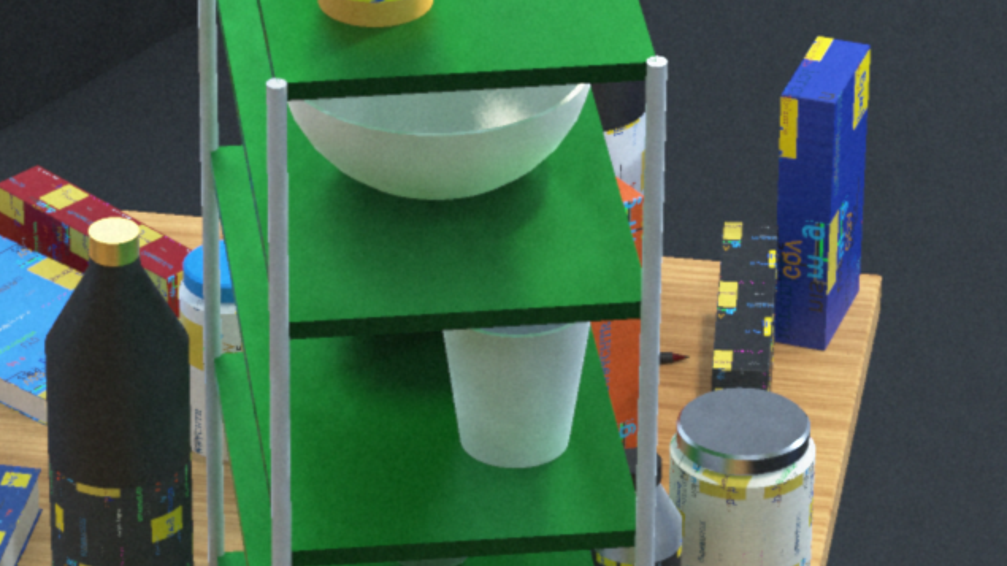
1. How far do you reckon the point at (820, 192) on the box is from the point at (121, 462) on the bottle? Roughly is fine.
0.6m.
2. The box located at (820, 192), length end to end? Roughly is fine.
0.2m.
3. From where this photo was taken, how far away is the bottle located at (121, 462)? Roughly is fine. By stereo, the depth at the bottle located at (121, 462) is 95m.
Roughly 4m. The 95m figure must have the wrong number or unit.
